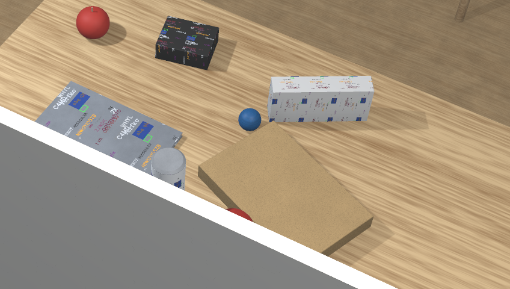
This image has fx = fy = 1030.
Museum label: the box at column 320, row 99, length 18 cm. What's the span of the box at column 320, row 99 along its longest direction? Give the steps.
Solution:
Physical span ≈ 18.0 cm (your figure)
So the length is 18.0 cm.
